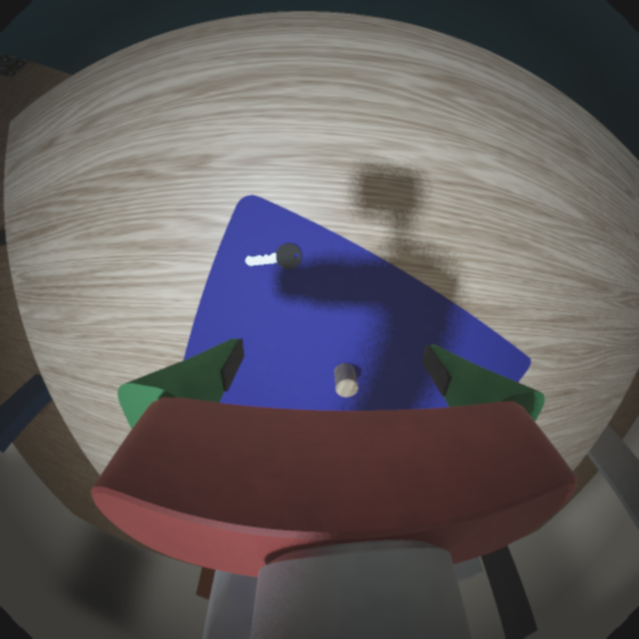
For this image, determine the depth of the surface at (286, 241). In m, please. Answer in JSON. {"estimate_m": 0.226}
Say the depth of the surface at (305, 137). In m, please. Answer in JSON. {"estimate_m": 0.19}
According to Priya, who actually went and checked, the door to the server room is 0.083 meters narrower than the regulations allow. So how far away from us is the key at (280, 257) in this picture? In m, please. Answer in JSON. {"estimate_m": 0.228}
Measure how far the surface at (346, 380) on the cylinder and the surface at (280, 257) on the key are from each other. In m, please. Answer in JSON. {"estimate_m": 0.128}
